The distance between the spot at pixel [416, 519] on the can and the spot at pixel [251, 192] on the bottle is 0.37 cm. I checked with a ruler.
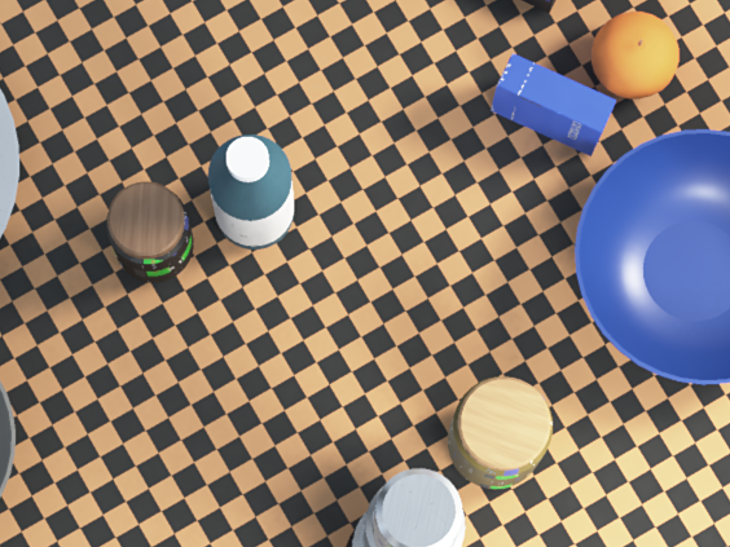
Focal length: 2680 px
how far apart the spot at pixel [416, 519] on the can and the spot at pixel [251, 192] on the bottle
I think there's been a mix-up: it looks like 0.37 m, not 0.37 cm.
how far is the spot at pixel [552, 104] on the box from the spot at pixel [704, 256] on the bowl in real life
~0.18 m
